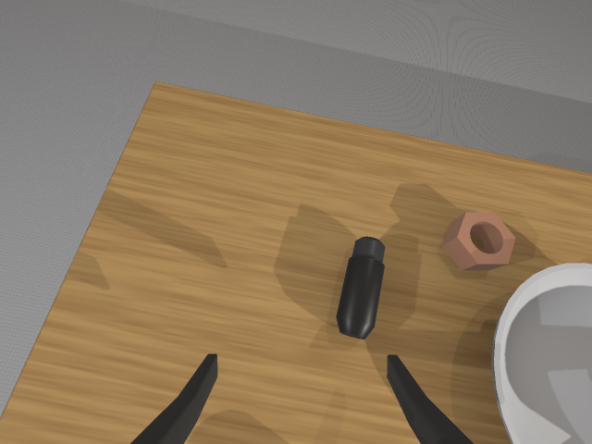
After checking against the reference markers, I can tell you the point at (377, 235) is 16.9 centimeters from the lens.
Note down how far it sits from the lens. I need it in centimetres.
16.9
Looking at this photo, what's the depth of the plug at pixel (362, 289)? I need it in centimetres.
14
